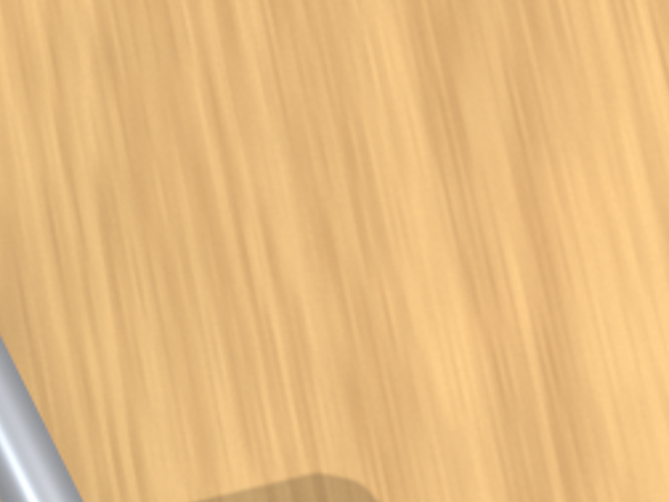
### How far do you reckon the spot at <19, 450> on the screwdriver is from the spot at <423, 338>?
6 centimeters

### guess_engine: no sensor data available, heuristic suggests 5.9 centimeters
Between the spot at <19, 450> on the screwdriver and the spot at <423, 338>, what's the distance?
6 centimeters

